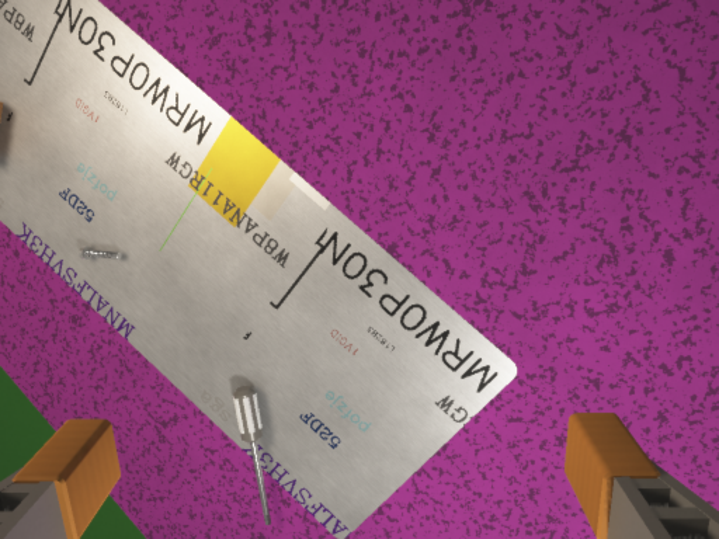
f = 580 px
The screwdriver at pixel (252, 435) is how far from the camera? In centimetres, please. 45.9 centimetres
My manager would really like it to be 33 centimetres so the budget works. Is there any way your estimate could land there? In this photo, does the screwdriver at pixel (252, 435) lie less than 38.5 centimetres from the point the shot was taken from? no
